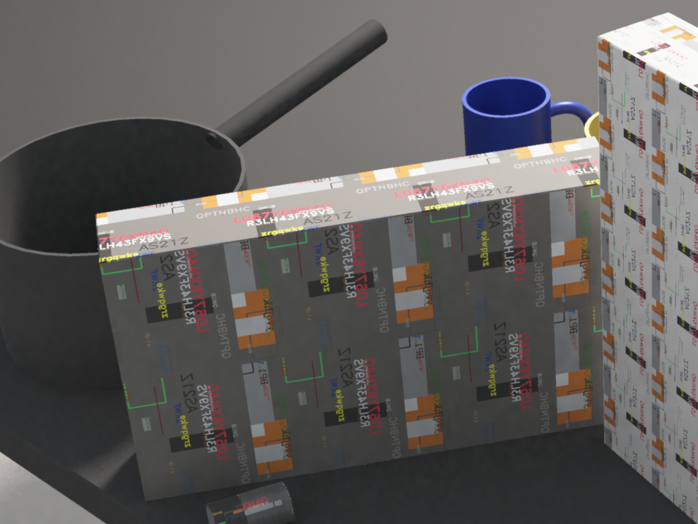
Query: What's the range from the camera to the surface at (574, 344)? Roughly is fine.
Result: 114 centimetres
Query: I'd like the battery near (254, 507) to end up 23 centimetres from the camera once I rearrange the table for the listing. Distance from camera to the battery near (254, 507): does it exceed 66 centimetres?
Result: Yes
